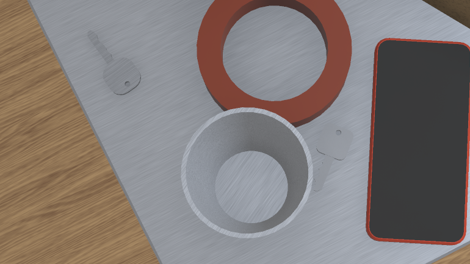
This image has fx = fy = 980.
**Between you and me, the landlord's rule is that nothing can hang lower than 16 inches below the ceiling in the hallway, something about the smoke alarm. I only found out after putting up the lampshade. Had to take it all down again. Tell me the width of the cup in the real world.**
3 inches.

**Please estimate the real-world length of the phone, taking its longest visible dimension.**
6 inches.

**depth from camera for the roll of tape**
27 inches.

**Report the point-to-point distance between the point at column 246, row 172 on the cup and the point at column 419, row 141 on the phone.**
5 inches.

